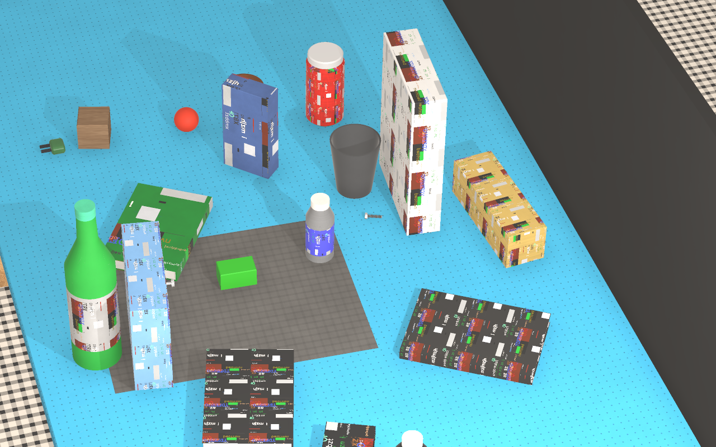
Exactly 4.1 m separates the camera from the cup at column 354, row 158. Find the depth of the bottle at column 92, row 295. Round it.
The depth is 3.7 m.
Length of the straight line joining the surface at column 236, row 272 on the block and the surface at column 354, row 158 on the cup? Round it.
It comes to 0.3 m.
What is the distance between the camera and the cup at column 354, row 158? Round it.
4.1 m, as you mentioned.
